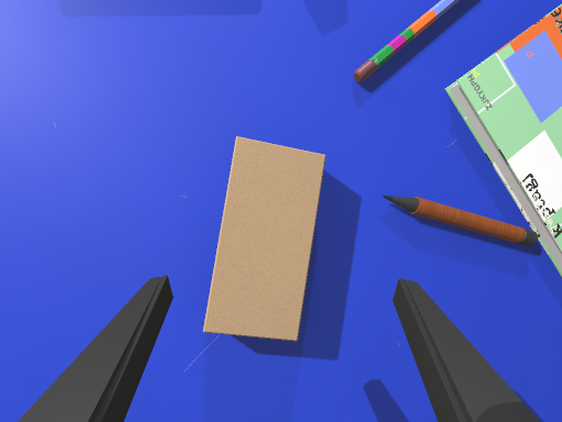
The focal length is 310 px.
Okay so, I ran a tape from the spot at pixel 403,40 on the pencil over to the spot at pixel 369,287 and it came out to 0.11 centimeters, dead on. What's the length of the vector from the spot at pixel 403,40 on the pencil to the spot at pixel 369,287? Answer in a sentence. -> About 15.4 centimeters, going by the photo. Is 0.11 centimeters a typo?
